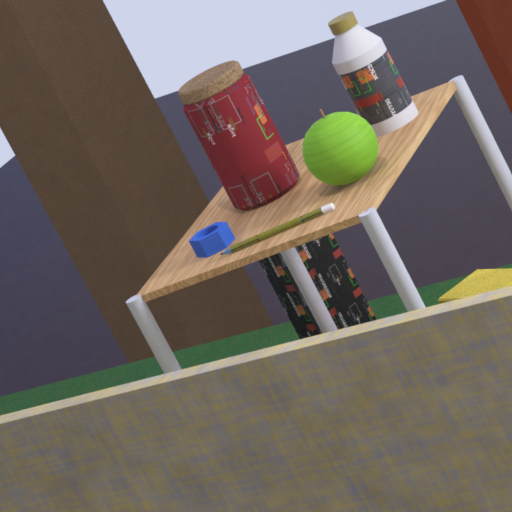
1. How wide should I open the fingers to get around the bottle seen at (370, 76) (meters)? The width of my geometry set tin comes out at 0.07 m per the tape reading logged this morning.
About 0.06 m.
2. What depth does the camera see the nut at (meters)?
About 2.92 m.
